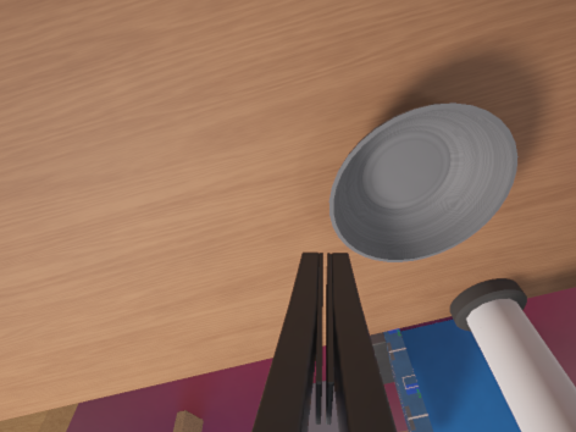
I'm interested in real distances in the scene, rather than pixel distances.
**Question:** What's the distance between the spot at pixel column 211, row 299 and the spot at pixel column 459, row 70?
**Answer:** 302 millimetres

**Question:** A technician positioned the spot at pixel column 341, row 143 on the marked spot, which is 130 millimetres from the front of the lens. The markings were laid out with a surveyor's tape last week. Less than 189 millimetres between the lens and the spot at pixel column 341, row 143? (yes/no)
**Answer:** yes

